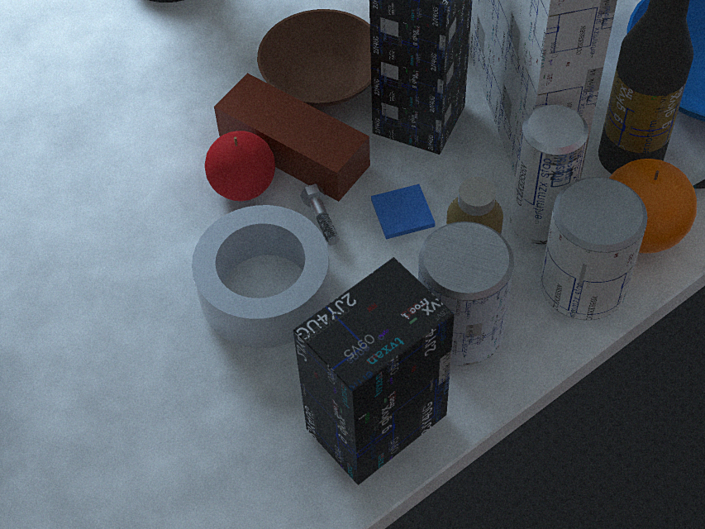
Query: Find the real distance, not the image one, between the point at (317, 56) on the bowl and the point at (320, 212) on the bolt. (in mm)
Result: 201
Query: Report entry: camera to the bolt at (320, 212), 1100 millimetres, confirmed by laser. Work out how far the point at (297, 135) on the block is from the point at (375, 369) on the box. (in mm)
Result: 339
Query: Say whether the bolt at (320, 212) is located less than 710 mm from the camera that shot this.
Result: no
